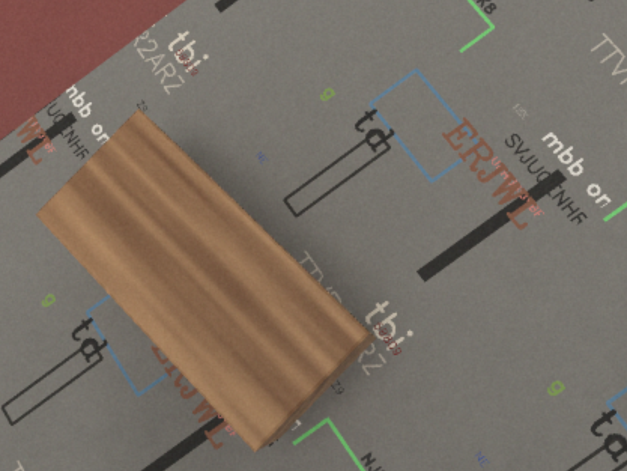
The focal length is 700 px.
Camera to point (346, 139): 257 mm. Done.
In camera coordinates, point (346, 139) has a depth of 257 mm.
